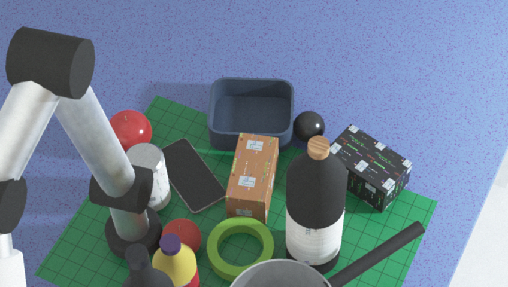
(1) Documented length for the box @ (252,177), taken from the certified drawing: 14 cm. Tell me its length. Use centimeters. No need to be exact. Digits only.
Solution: 14
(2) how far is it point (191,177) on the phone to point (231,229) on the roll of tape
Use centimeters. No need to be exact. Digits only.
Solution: 13
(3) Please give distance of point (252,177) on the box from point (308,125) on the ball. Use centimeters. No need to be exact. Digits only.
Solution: 15
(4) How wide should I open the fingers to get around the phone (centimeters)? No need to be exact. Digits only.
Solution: 7
